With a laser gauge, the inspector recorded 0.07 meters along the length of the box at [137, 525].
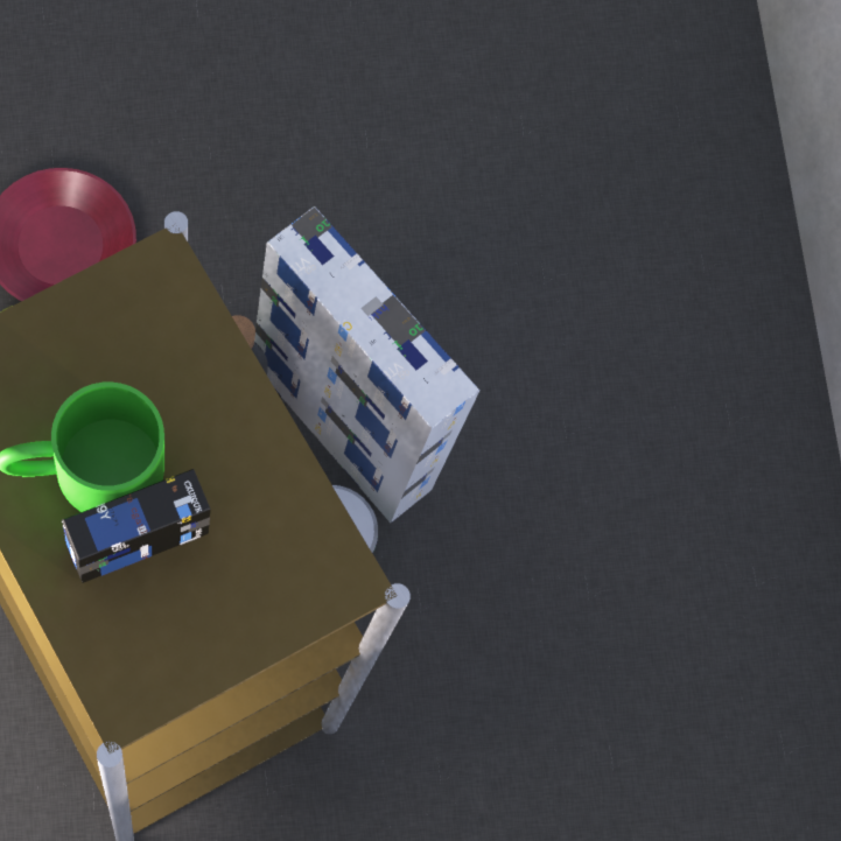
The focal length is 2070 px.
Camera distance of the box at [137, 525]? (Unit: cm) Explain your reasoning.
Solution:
Actual size = 7.0 cm (given)
Endpoints: (70, 552), (205, 499)
Size in pixels = √((205 − 70)² + (552 − 499)²) = 145 px
Depth = focal length × actual size / size in pixels = 2070 × 7.0 / 145 = 99.9 cm
